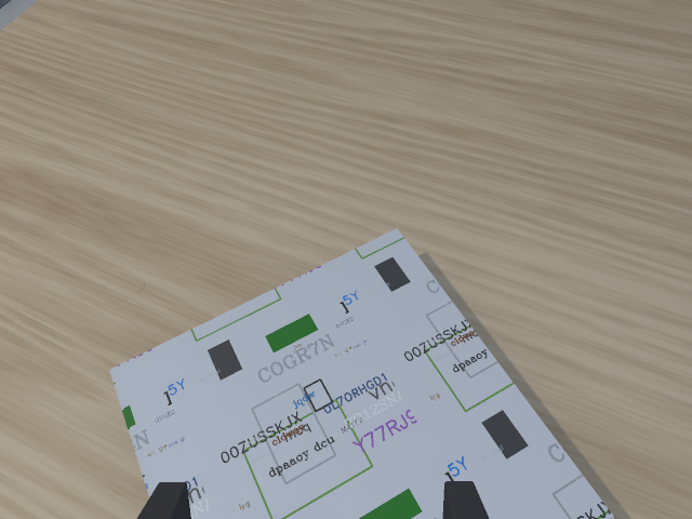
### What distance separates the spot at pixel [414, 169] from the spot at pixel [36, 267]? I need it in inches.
7.4 in

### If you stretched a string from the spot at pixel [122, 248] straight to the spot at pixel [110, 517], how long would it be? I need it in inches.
4.7 in

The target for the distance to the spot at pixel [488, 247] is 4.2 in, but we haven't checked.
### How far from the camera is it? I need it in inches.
9.8 in

